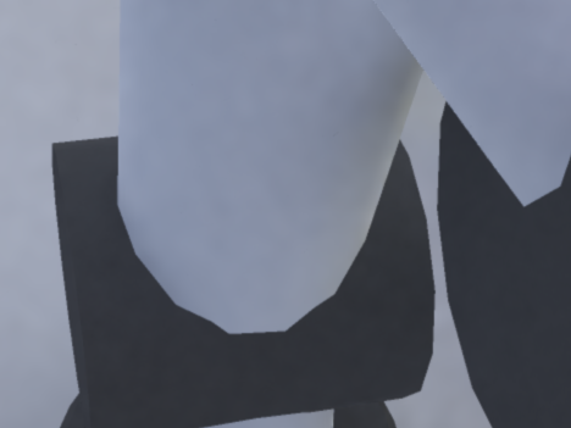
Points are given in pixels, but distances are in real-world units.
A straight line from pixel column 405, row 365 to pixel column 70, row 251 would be 4.2 inches long.
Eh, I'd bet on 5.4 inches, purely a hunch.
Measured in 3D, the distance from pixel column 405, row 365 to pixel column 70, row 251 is 4.2 inches.
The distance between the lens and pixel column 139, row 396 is 14.3 inches.
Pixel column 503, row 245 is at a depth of 10.1 inches.
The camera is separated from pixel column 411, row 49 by 9.1 inches.
